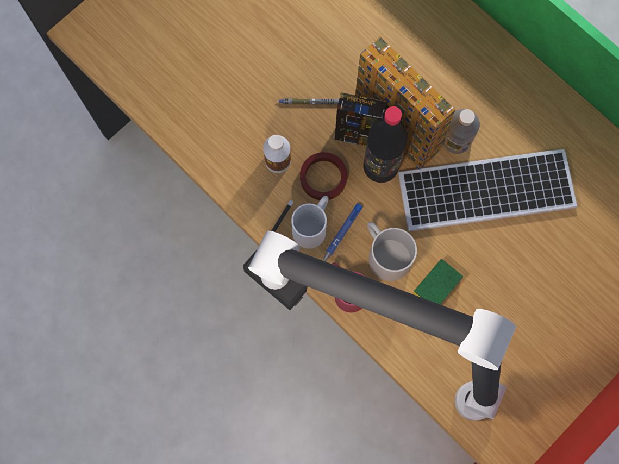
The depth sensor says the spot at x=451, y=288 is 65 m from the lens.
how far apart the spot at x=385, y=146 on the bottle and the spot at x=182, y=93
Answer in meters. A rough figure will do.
~0.5 m
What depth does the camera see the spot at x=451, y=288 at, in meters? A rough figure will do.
About 1.9 m, going by the photo. Is 65 m a typo?
